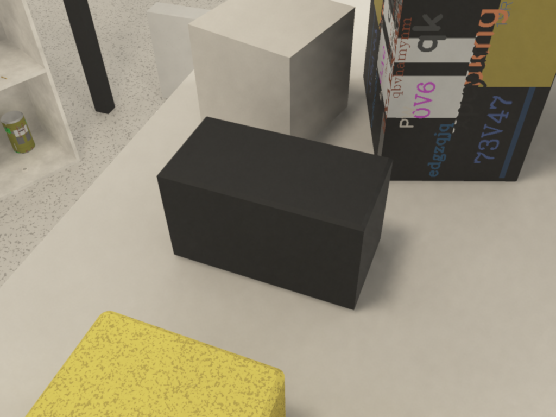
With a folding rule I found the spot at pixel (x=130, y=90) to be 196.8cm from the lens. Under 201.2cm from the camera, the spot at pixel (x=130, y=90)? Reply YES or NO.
YES
